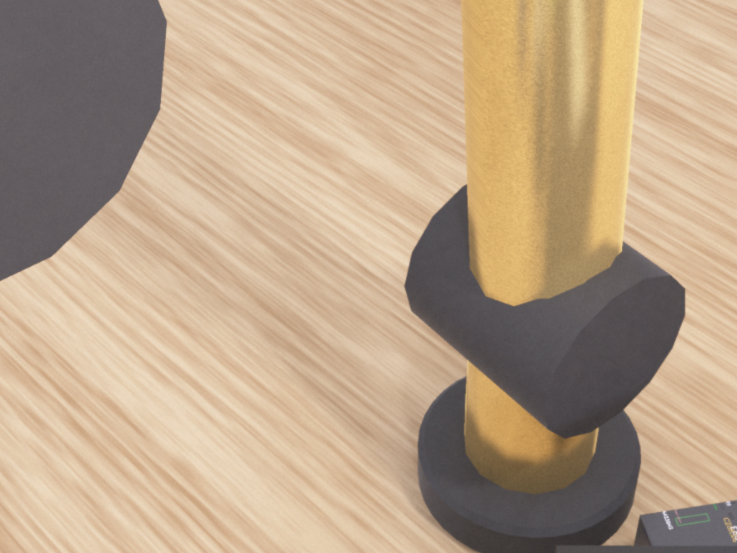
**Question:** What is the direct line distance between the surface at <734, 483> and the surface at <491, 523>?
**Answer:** Around 16.9 centimetres, point to point.

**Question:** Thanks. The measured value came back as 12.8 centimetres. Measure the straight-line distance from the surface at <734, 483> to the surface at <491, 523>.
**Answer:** 12.8 centimetres

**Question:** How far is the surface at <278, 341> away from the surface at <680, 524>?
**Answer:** I get 24.4 centimetres.

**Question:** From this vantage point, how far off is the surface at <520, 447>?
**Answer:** 56.7 centimetres from the camera.

